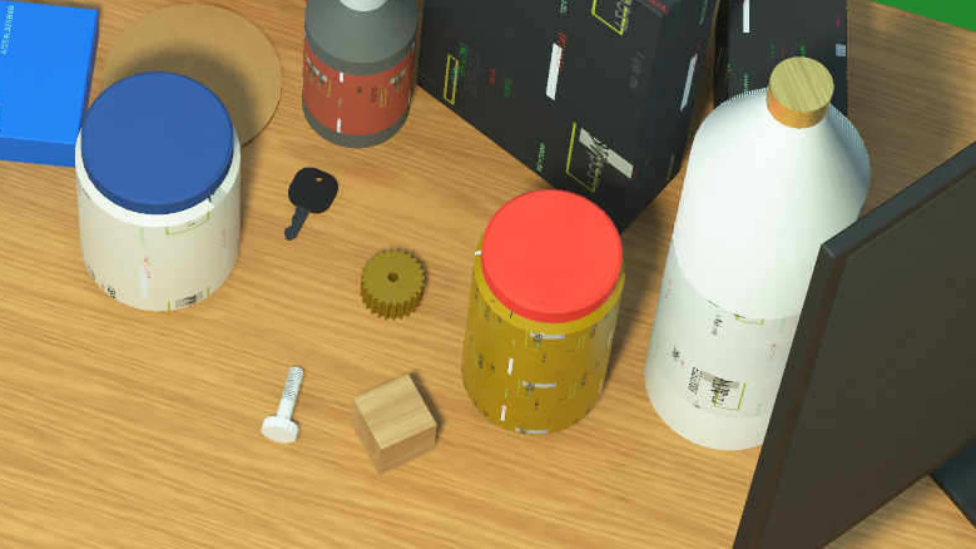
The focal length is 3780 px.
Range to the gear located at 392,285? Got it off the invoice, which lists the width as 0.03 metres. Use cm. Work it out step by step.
True size ≈ 3.0 cm (from the question)
Endpoints: (361, 285), (424, 285)
Size in pixels = 424 - 361 = 63 px
Depth = focal length * true size / size in pixels = 3780 * 3.0 / 63 = 180.0 cm
